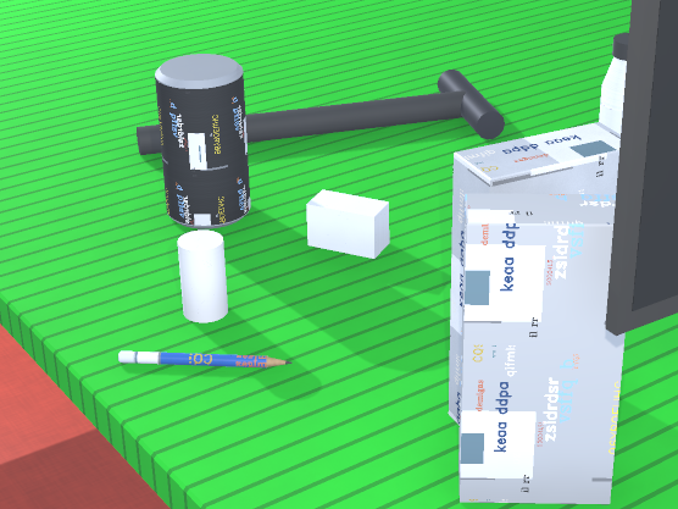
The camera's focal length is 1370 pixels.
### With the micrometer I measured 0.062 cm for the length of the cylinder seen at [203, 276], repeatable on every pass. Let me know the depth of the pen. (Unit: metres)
0.887 metres.

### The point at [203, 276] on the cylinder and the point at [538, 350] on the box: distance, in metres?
0.291 metres.

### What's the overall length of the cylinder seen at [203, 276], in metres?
About 0.062 metres, going by the photo. Is 0.062 cm a typo?

